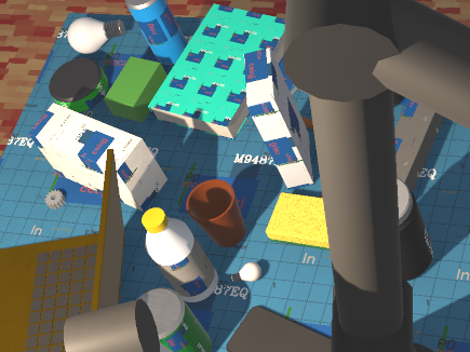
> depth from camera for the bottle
The bottle sits about 162 centimetres away.
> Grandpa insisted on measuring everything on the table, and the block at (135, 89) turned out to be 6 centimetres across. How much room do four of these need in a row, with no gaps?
It works out to 24 centimetres.
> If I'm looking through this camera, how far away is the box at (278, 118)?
160 centimetres.
